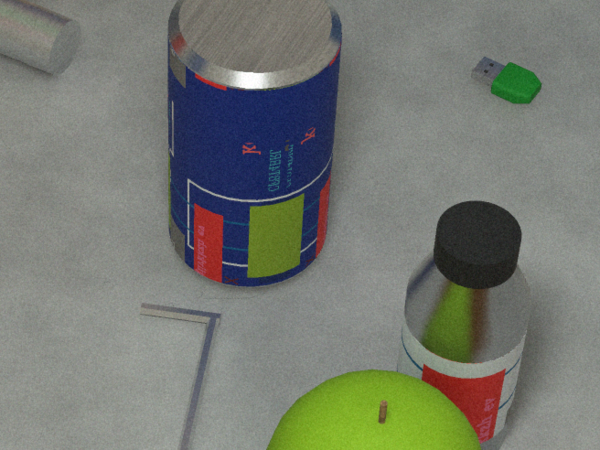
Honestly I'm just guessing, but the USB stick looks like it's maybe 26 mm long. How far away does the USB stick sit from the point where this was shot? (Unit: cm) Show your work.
True size ≈ 3.1 cm
Opposite edges: (476, 65), (536, 94)
Size in pixels = √((536 - 476)² + (94 - 65)²) = 67 px
Focal length ≈ 2000 px
Distance = focal length × true size / size in pixels = 2000 × 3.1 / 67 = 92.5 cm
